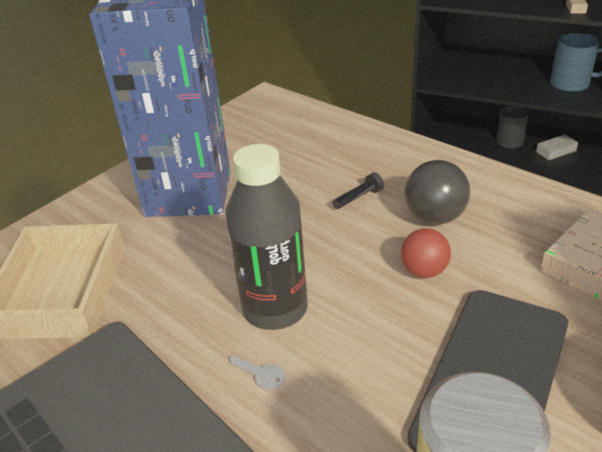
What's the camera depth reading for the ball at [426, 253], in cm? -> 50.3 cm
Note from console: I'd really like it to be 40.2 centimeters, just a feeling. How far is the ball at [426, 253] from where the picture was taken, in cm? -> 50.3 cm
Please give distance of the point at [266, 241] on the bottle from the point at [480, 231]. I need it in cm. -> 22.2 cm
